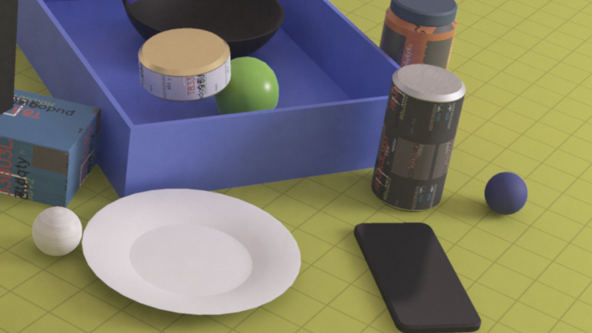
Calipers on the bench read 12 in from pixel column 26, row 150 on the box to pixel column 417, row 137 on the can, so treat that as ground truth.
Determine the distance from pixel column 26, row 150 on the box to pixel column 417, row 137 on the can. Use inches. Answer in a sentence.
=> A string stretched from pixel column 26, row 150 on the box to pixel column 417, row 137 on the can would measure 12 in.
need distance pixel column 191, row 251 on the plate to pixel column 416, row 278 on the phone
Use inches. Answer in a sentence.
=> The 3D distance between pixel column 191, row 251 on the plate and pixel column 416, row 278 on the phone comes to 6.7 in.
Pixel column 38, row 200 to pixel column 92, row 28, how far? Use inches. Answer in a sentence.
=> The Euclidean distance from pixel column 38, row 200 to pixel column 92, row 28 measures 12.2 in.
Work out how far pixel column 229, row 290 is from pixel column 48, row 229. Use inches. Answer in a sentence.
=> The straight-line distance between pixel column 229, row 290 and pixel column 48, row 229 is 5.4 in.
